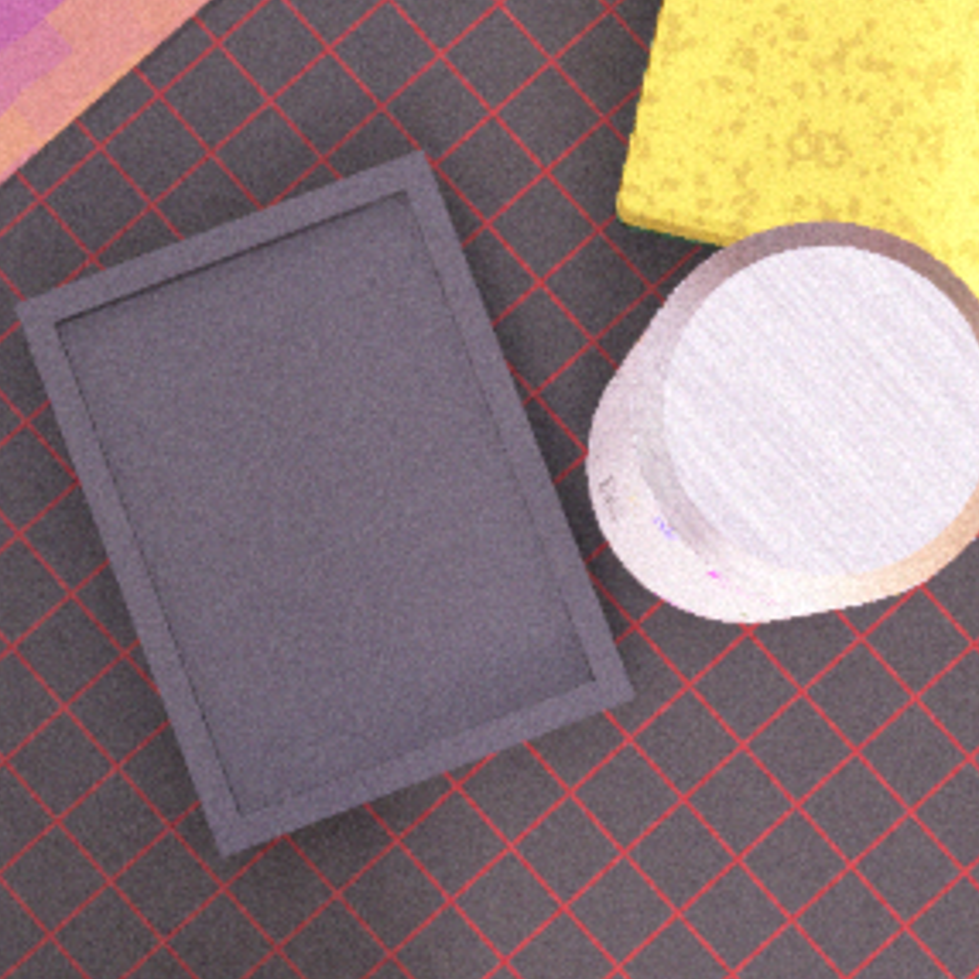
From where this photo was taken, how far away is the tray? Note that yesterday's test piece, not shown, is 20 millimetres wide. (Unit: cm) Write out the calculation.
Actual size ≈ 7.3 cm
Opposite edges: (119, 580), (528, 423)
Size in the image = √((528 − 119)² + (580 − 423)²) = 438 px
Focal length ≈ 4030 px
Depth = focal length × actual size / size in the image = 4030 × 7.3 / 438 = 67.2 cm
